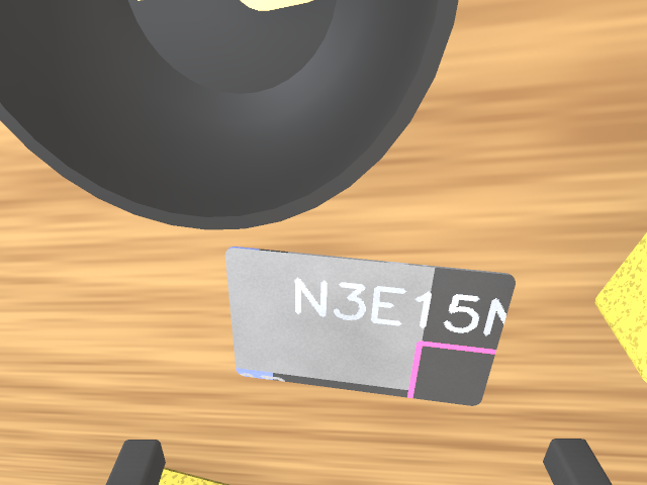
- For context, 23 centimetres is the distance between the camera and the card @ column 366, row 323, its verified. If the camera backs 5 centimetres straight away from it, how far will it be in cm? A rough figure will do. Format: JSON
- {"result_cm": 28}
